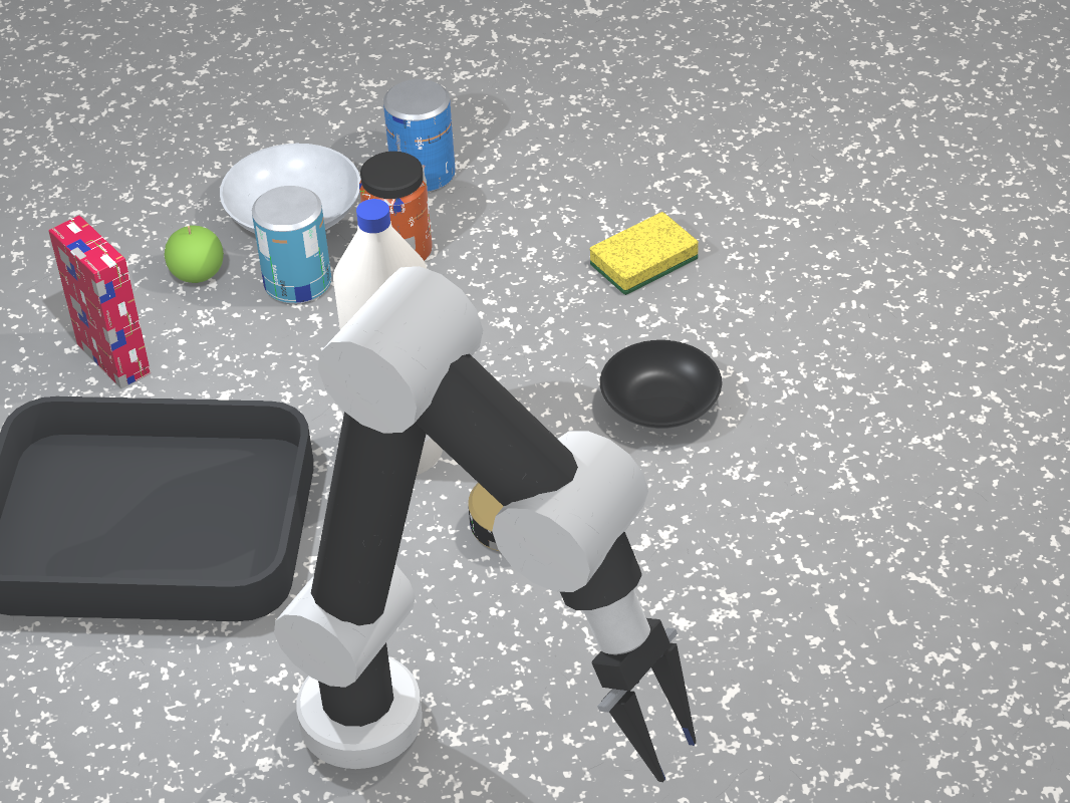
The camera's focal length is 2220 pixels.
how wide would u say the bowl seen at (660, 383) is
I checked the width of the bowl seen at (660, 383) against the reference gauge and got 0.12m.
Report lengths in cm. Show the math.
Actual size ≈ 12.0 cm (your figure)
Answer: 12.0 cm
